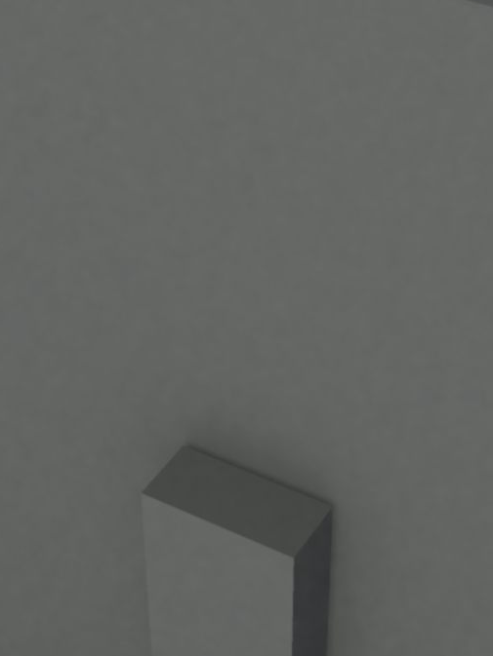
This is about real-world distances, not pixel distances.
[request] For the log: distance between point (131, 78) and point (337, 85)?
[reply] The distance from point (131, 78) to point (337, 85) is 0.066 m.
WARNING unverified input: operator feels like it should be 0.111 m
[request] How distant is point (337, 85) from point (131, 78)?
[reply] The direct distance between point (131, 78) and point (337, 85) works out to 0.066 m.
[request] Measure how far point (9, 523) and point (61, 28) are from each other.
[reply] The Euclidean distance from point (9, 523) to point (61, 28) measures 0.228 m.
